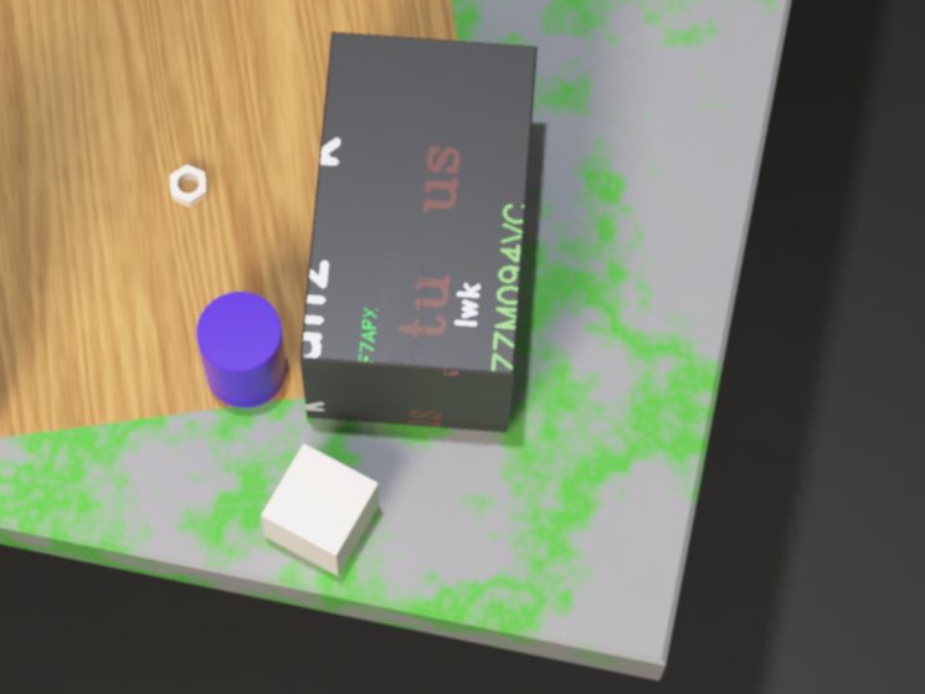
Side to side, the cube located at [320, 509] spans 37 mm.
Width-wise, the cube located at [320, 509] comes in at 37 mm.
